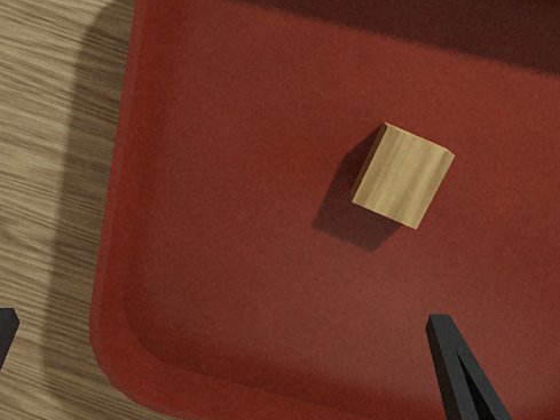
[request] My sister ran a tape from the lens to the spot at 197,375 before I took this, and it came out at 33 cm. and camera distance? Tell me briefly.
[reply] You said it's 33 cm.
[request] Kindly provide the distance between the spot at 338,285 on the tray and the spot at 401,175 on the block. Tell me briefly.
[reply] I get 7.9 cm.
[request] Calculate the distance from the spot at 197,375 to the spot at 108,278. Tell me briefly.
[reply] It comes to 9 cm.
